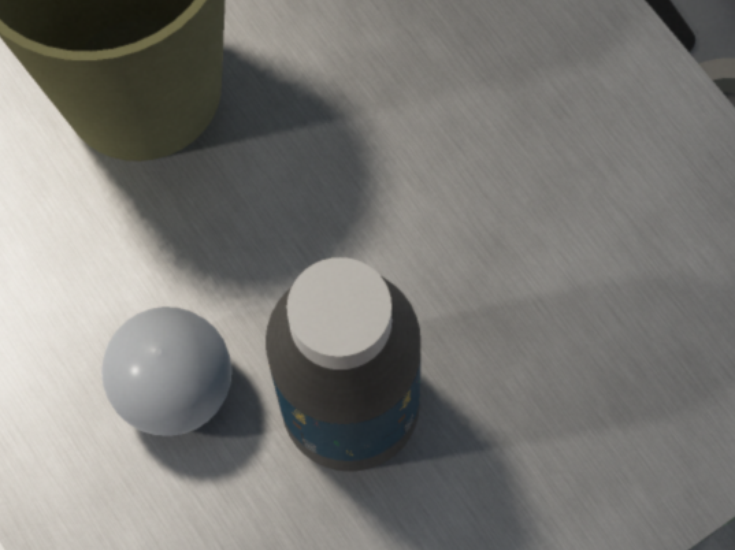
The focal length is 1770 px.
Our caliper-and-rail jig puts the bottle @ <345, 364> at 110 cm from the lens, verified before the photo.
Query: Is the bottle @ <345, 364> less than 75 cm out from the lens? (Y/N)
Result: N.
